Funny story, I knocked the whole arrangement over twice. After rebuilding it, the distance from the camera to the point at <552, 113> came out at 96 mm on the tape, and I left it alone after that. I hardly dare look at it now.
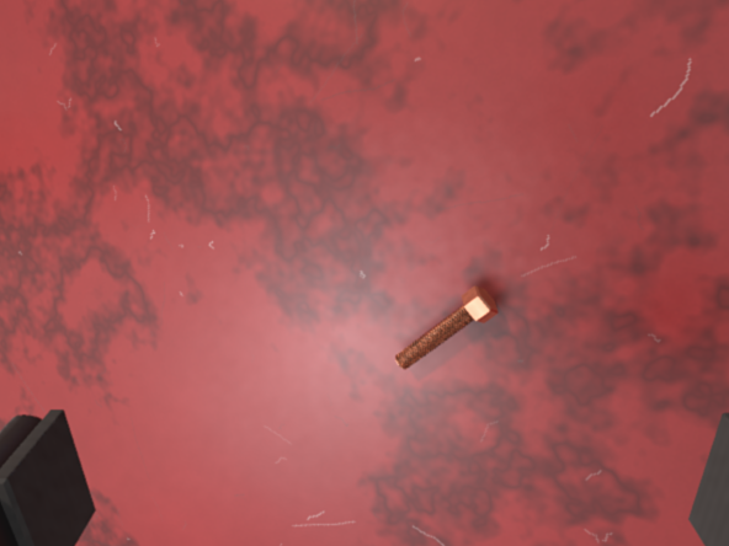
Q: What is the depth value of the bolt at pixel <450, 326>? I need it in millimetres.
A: approximately 106 mm
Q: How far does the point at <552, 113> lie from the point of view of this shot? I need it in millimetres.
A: 96 mm
